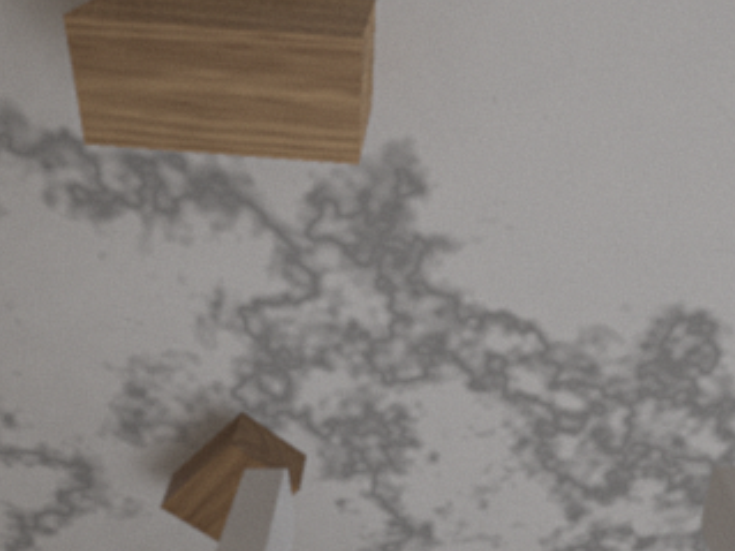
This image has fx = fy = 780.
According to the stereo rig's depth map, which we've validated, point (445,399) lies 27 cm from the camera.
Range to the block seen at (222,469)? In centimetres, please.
27

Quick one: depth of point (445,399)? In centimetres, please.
27

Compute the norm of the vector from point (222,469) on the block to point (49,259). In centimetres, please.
8.9

